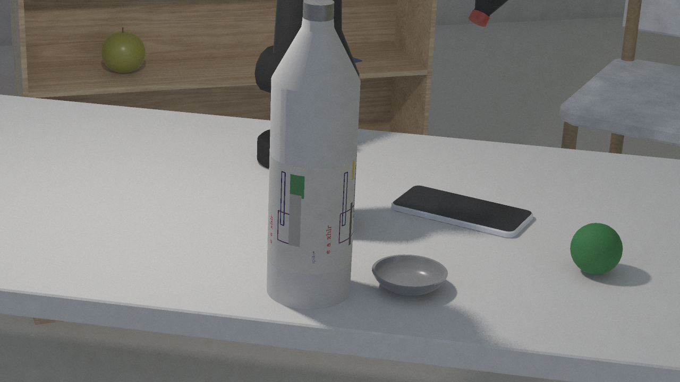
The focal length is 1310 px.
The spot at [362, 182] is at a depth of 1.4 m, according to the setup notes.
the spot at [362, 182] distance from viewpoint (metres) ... 1.4
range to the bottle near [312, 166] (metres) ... 1.07
